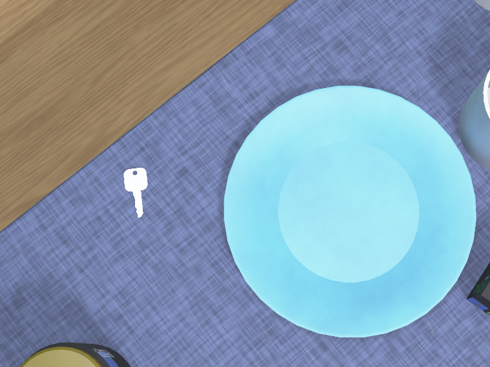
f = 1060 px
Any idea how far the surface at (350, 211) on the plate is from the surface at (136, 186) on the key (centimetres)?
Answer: 17.7
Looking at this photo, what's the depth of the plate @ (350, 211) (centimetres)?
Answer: 86.9
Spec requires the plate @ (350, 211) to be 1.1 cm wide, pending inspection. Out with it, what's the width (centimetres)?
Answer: 20.3
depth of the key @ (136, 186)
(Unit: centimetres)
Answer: 87.4
